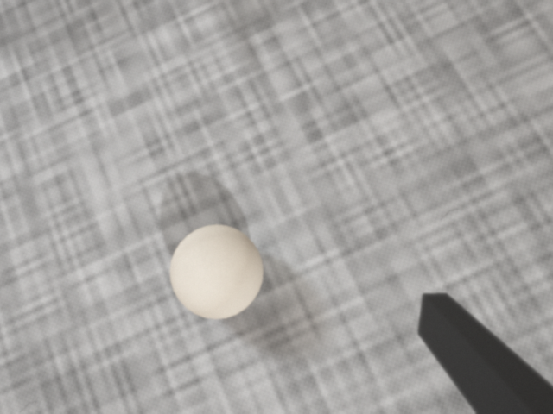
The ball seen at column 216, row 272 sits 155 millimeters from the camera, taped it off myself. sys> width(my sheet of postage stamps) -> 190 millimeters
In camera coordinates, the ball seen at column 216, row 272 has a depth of 155 millimeters.
